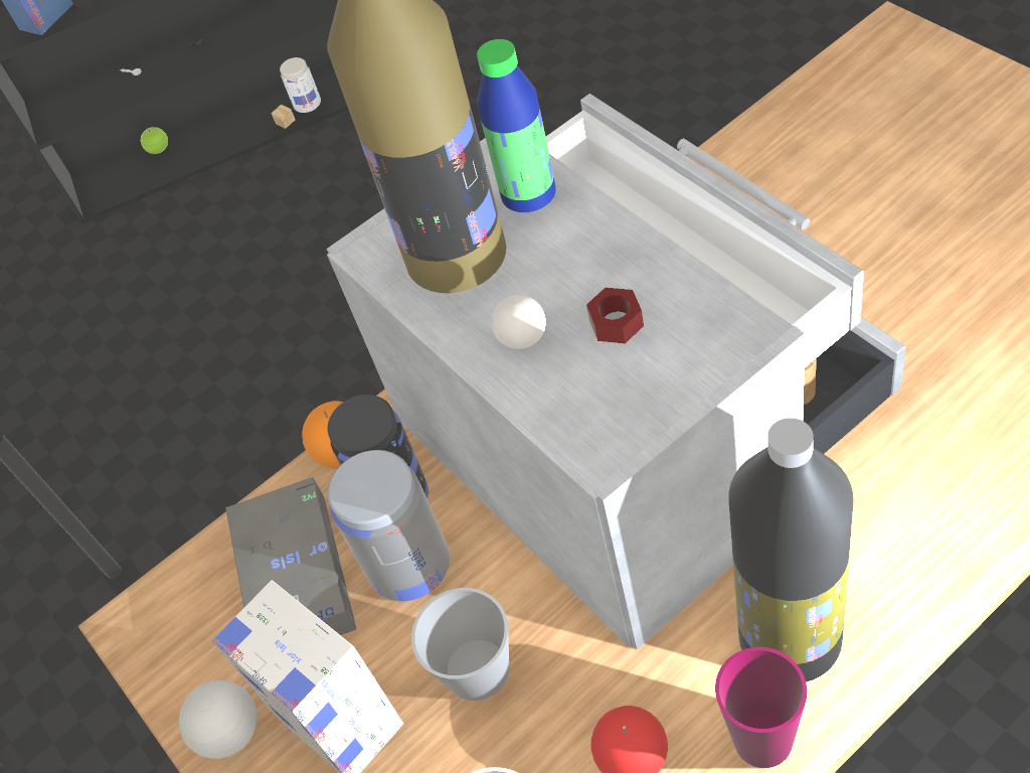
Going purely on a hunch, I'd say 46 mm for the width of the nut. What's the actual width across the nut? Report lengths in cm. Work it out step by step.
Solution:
Distance ~ 97.9 cm
Edge pixels: (591, 325), (639, 306)
Size in the image = sqrt((639 - 591)**2 + (325 - 306)**2) = 52 px
Focal length ~ 1260 px
True size = distance * size in the image / focal length = 97.9 * 52 / 1260 = 4.0 cm
